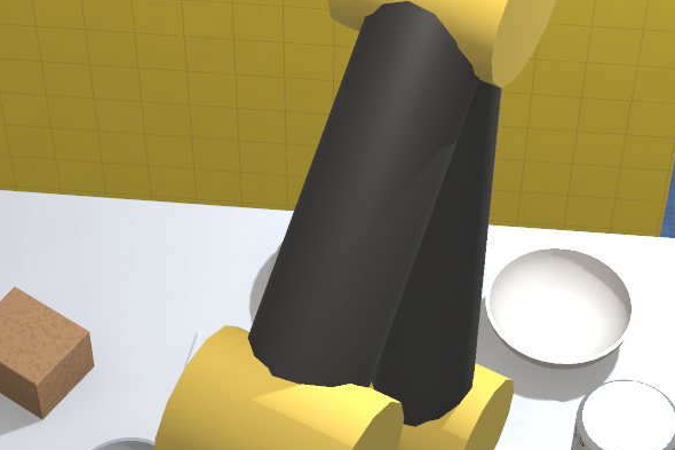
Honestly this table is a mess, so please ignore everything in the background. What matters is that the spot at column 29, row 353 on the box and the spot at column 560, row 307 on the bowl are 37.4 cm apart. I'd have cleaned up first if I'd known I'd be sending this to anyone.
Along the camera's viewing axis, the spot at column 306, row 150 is 175.3 cm out.
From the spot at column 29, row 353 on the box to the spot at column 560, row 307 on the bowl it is 37.4 cm.
